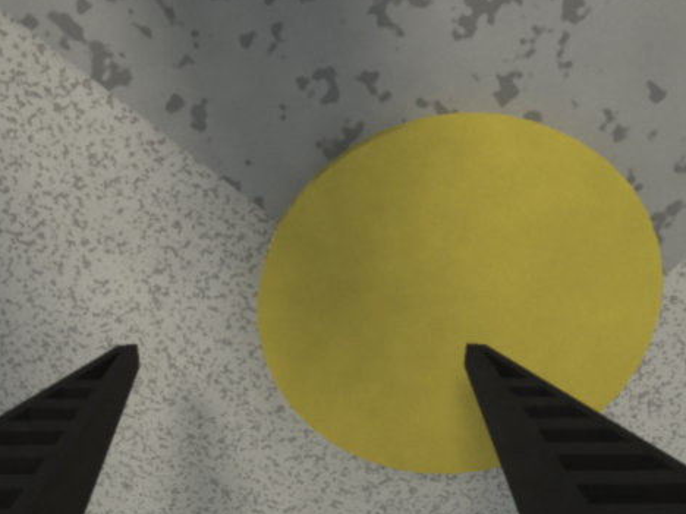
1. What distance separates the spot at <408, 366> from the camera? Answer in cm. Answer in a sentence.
The camera sees the spot at <408, 366> at a depth of 13.2 centimeters.
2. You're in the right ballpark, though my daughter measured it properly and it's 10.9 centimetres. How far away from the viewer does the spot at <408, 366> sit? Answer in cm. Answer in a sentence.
The spot at <408, 366> is at a depth of 10.9 centimeters.
